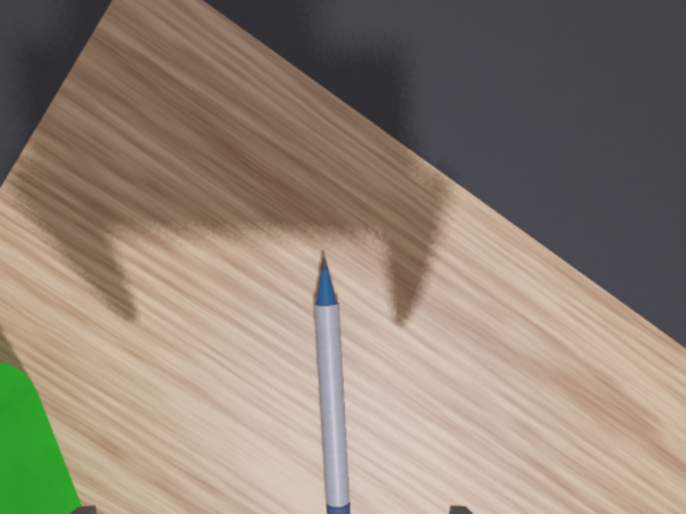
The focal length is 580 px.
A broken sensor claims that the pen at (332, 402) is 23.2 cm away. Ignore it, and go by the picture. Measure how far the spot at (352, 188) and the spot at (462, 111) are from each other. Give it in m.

Around 0.045 m, point to point.

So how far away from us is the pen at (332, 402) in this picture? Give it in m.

It's roughly 0.199 m from the lens.

